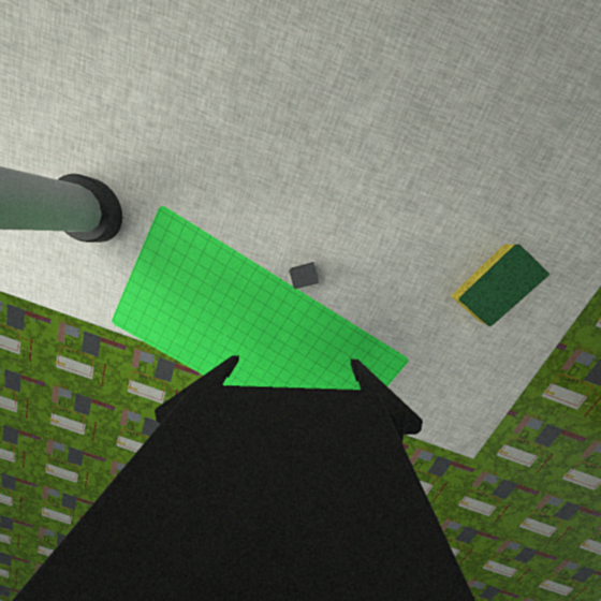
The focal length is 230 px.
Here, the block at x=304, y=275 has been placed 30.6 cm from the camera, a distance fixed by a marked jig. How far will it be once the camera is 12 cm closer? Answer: Going by the figure you gave, it's 18.6 cm.
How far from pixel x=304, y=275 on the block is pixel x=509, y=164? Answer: Straight line: 30 cm.
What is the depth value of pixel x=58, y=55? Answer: 28.9 cm.
